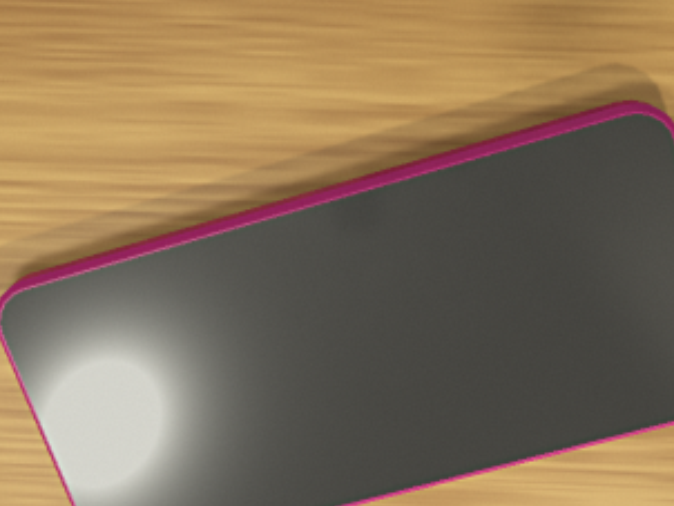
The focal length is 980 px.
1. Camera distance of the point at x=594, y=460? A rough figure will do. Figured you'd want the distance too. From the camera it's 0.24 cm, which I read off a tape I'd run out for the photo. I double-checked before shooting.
Roughly 0.24m. The 0.24 cm figure must have the wrong number or unit.
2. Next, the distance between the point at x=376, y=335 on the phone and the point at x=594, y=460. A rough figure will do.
About 0.07m.
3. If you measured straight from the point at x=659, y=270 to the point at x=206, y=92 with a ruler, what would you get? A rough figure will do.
I'd say 0.11m.
